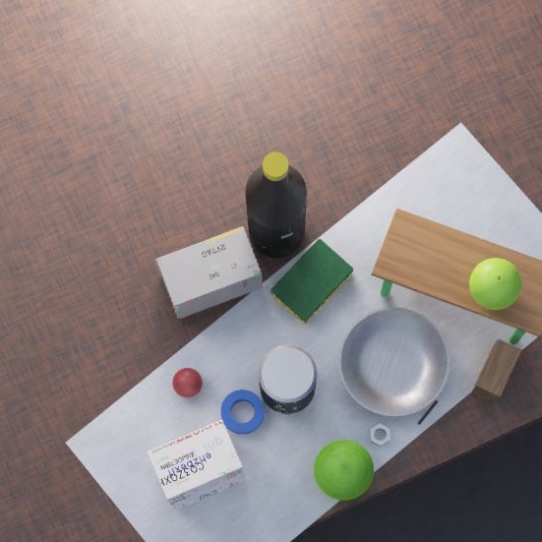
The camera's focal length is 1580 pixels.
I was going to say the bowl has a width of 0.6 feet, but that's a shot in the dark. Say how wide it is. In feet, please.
0.5

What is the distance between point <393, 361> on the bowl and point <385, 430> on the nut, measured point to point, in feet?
0.3

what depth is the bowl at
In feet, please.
6.9

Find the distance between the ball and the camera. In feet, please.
6.8

